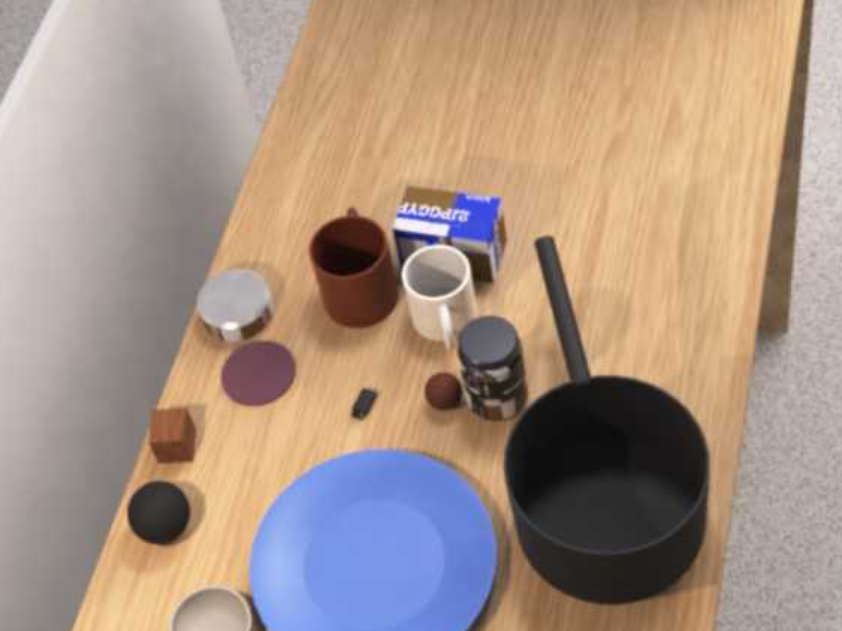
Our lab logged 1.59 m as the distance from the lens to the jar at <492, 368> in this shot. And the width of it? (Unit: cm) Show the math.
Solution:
Depth ≈ 159.0 cm (as stated)
Endpoints: (462, 373), (524, 362)
Size in pixels = sqrt((524 - 462)^2 + (373 - 362)^2) = 63 px
Focal length ≈ 1670 px
True size = depth * size in pixels / focal length = 159.0 * 63 / 1670 = 6.0 cm
